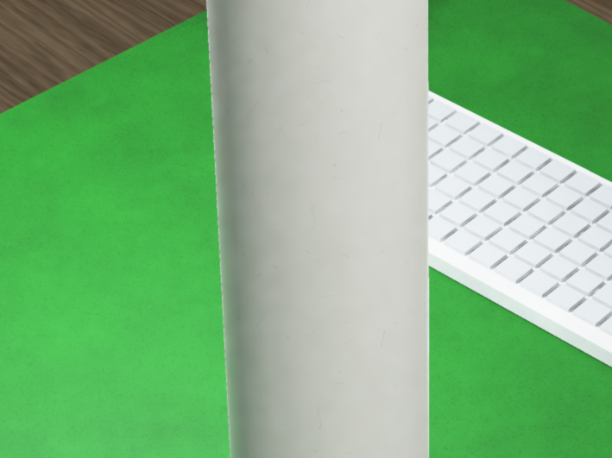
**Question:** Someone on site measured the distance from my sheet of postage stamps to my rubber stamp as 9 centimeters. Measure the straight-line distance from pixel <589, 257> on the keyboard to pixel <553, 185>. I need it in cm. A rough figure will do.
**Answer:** 7

